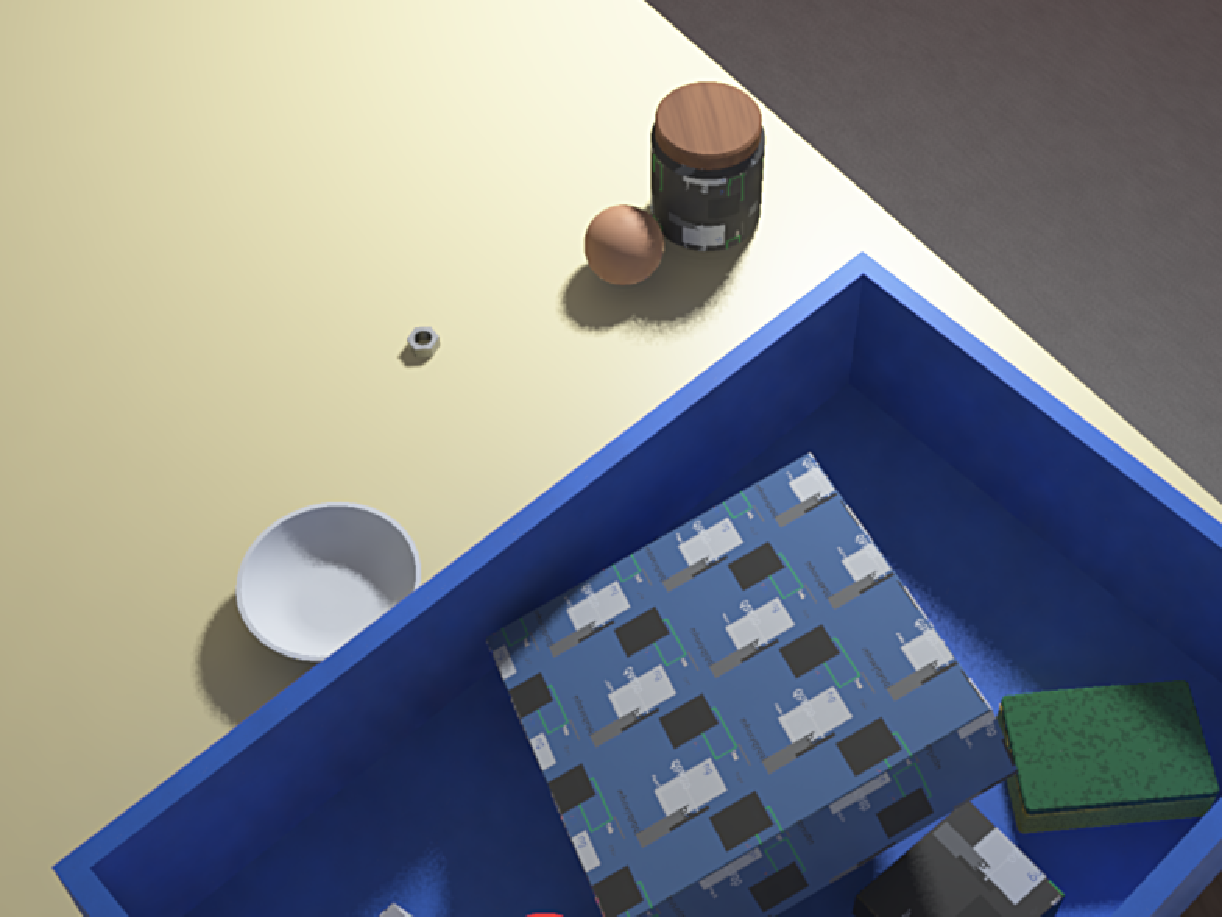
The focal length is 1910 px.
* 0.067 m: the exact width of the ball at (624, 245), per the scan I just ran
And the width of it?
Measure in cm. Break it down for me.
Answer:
Actual size = 6.7 cm (from the question)
So the width is 6.7 cm.
